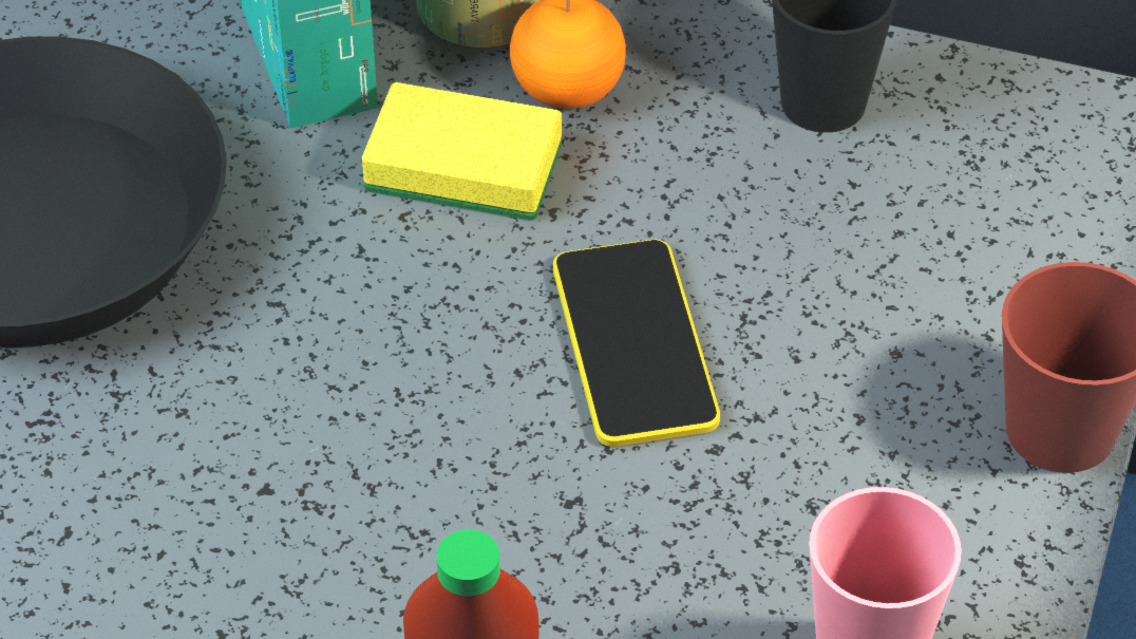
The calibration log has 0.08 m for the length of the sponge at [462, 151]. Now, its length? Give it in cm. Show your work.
True size ≈ 8.0 cm (given)
There's nothing to calculate: the length is 8.0 cm.
